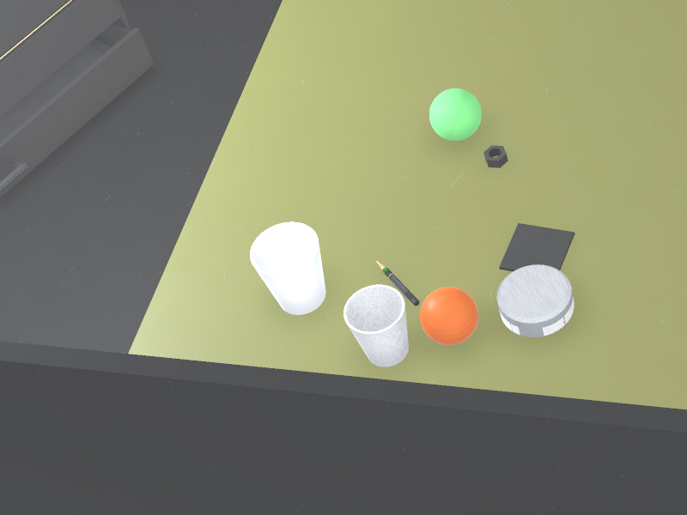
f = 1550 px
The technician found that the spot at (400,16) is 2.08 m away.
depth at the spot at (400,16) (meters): 2.08
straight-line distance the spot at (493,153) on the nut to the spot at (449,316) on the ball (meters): 0.29
